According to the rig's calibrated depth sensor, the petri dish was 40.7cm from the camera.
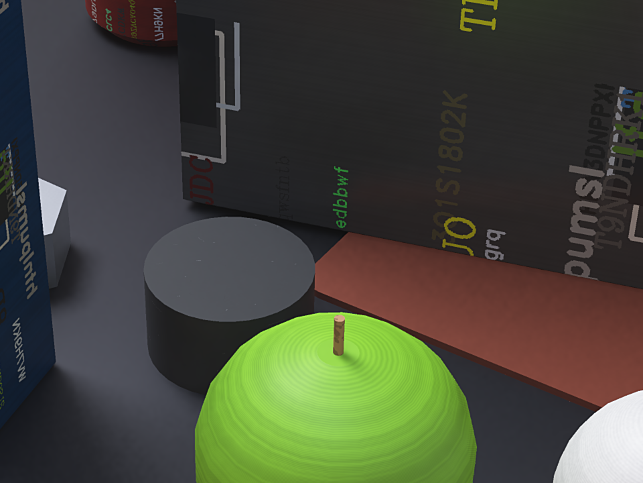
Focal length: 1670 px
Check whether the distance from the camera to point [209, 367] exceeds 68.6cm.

No

